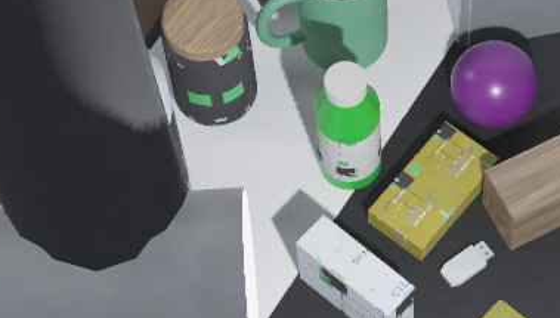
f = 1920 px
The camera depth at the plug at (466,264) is 55.8 in.
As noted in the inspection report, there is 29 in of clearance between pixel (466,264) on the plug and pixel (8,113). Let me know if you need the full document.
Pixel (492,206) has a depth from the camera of 55.6 in.
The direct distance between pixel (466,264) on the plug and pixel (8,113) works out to 29 in.
